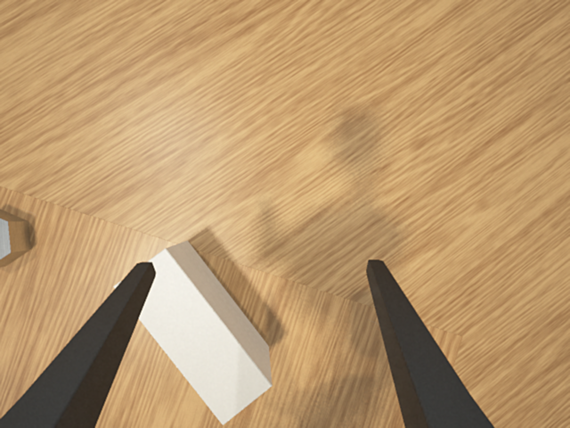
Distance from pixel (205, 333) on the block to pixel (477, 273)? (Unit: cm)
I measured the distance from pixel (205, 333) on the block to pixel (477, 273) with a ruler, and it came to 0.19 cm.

It looks closer to 23.9 cm, so I'd double-check that 0.19 cm.

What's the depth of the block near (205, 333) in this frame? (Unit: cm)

about 19.2 cm

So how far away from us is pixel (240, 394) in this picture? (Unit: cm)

about 19.4 cm

